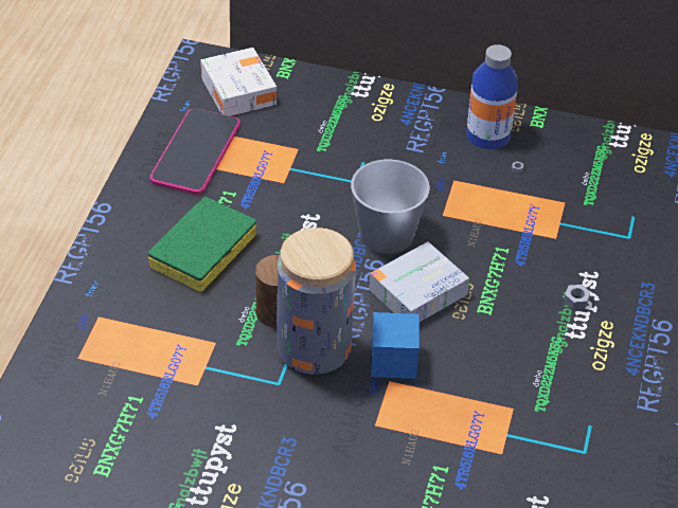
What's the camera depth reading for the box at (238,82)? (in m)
2.13
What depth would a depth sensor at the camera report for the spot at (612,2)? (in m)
2.31
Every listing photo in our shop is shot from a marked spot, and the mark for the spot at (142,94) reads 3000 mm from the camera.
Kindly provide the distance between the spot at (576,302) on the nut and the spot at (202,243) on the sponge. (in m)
0.41
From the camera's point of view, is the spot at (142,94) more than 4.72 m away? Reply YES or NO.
NO
